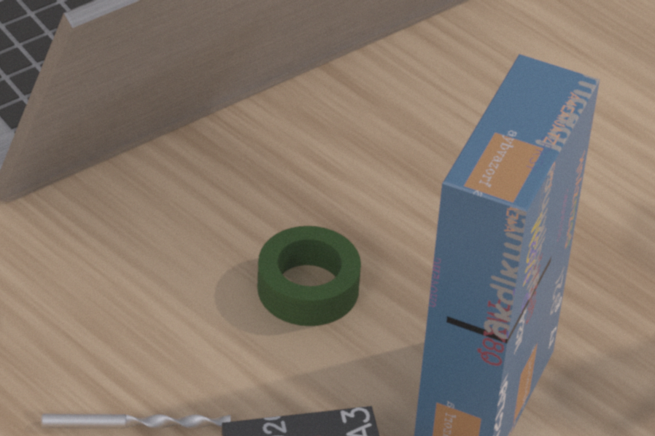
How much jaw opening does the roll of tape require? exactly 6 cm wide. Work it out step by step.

True size = 6.0 cm, as given
Answer: 6.0 cm
